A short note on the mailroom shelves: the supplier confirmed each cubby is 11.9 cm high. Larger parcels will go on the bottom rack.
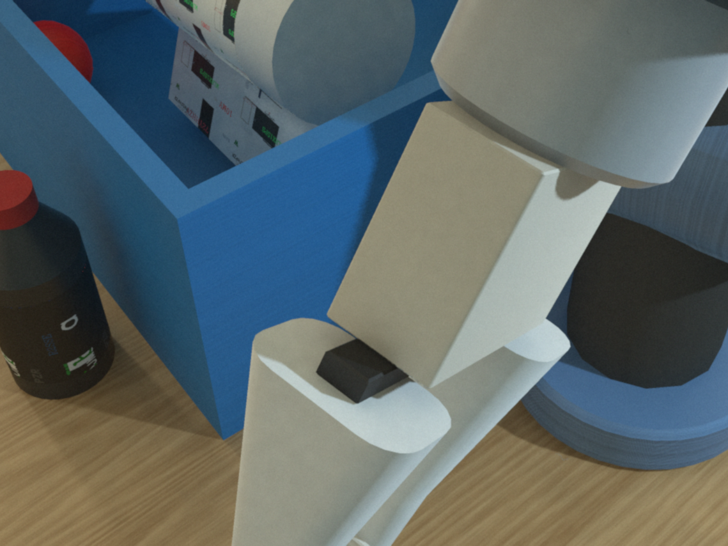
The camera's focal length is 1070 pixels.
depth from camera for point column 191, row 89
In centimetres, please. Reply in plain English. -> I'd say 72.7 cm.
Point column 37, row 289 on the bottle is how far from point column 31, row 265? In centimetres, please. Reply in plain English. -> I'd say 1.4 cm.
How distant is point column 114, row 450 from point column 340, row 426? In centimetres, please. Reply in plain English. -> About 41.3 cm.
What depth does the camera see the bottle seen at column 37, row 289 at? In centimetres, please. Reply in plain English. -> 54.4 cm, roughly.
